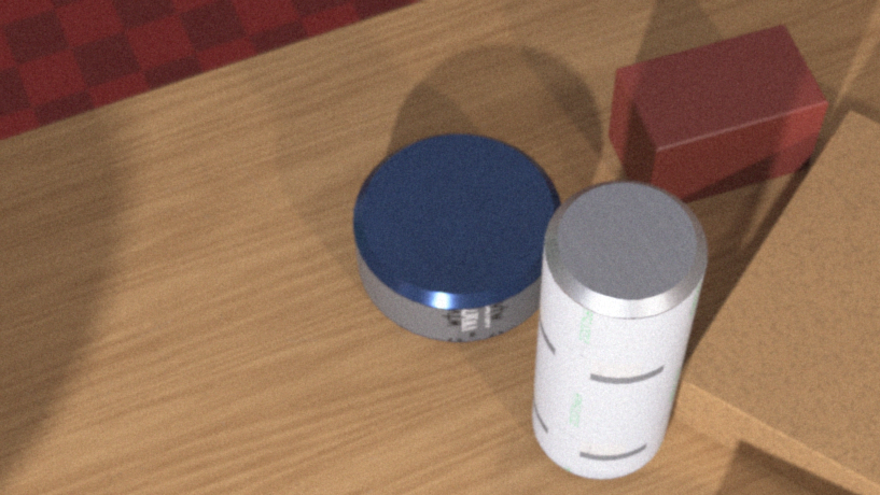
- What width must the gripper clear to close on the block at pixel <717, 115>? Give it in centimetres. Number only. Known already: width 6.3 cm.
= 6.3
